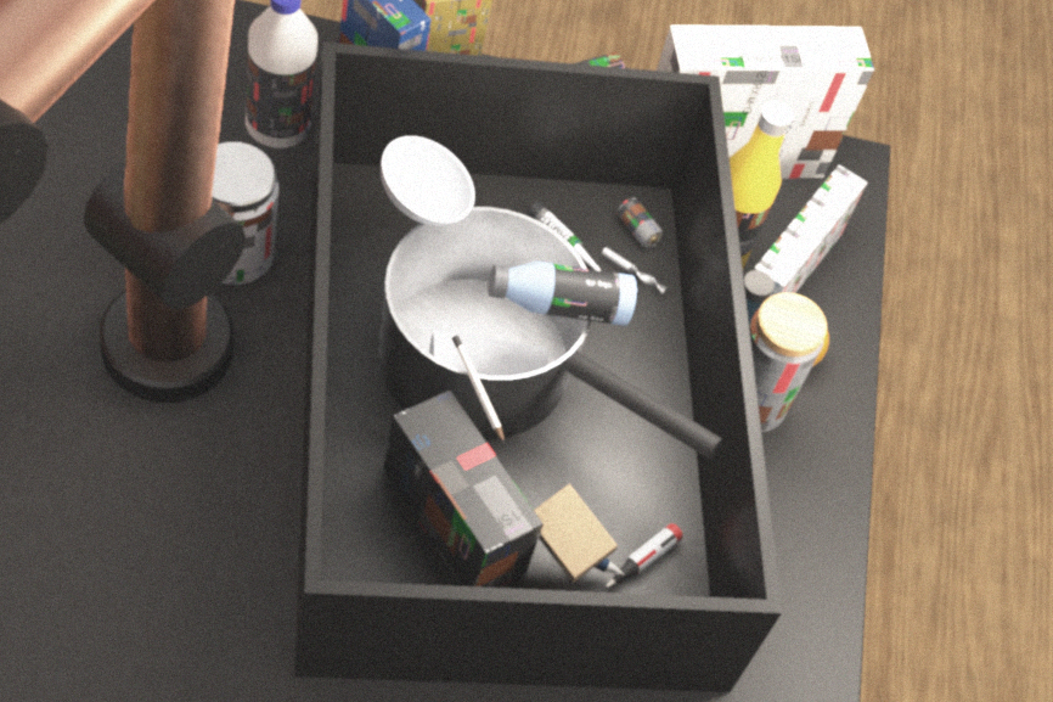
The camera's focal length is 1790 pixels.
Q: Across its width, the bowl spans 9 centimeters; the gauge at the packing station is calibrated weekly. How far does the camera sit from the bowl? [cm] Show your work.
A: Actual size = 9.0 cm (given)
Edge pixels: (389, 144), (461, 217)
Size in the image = sqrt((461 - 389)^2 + (217 - 144)^2) = 103 px
Distance from the camera = focal length * actual size / size in the image = 1790 * 9.0 / 103 = 156.4 cm
